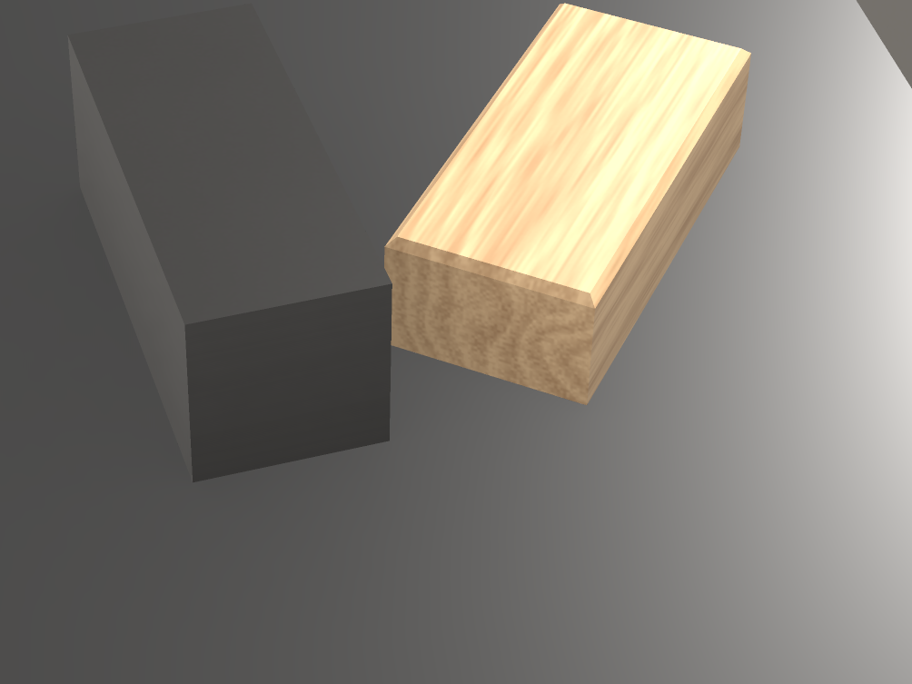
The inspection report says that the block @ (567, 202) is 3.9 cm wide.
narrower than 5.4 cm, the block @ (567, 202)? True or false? True
